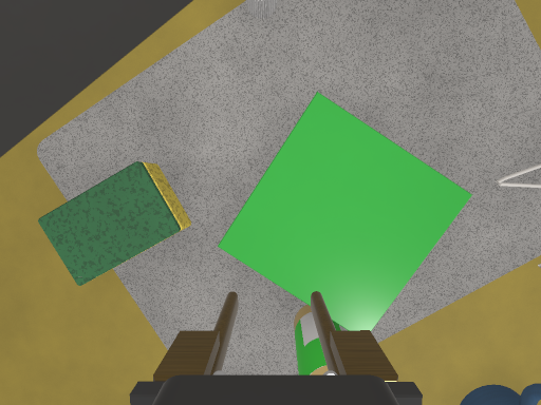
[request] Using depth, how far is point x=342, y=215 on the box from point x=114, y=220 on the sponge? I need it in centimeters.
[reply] 18
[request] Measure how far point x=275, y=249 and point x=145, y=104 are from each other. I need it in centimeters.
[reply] 17.1
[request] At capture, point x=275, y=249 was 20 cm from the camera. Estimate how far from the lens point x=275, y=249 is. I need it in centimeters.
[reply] 20
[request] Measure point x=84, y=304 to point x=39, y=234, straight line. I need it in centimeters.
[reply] 7.8
